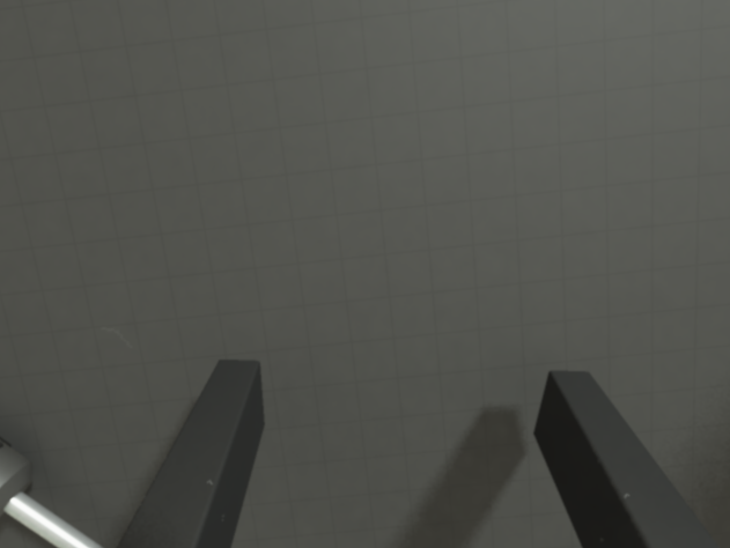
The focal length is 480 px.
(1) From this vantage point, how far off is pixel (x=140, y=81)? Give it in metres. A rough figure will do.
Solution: 0.1 m
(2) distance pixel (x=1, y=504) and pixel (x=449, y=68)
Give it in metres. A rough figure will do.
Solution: 0.14 m
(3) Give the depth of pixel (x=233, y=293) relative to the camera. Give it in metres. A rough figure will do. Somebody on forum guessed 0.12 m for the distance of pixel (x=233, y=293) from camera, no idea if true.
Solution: 0.11 m
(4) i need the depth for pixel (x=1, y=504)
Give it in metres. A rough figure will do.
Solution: 0.11 m
